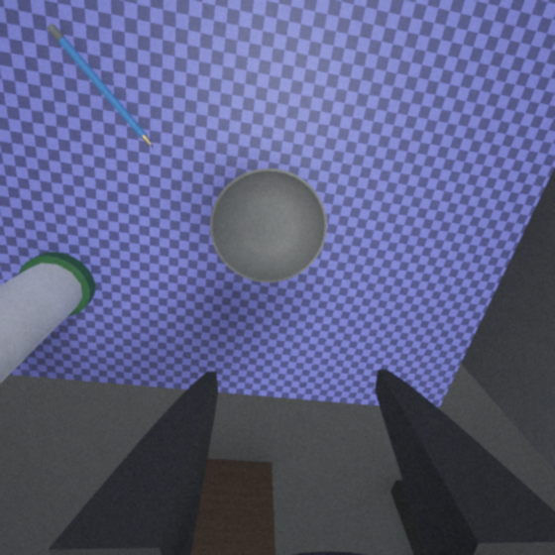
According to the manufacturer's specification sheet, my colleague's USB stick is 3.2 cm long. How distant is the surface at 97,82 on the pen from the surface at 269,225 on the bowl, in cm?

24.3 cm

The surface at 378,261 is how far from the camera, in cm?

46 cm

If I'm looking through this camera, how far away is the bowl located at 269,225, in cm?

42.6 cm

